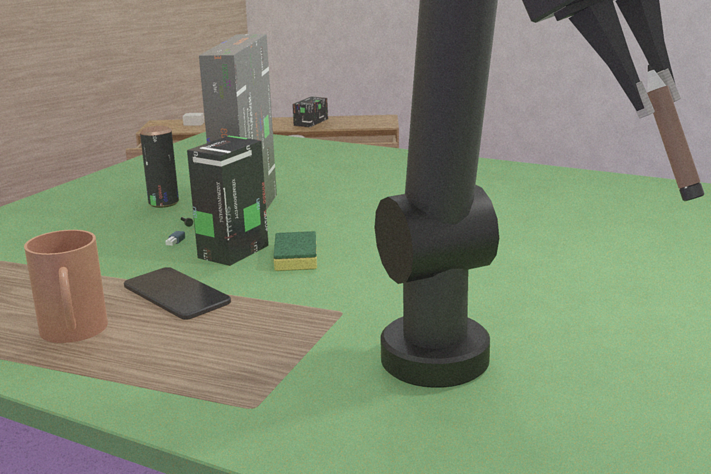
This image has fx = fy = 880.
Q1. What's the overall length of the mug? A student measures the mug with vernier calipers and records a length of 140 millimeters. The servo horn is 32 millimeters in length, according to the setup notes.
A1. 140 millimeters

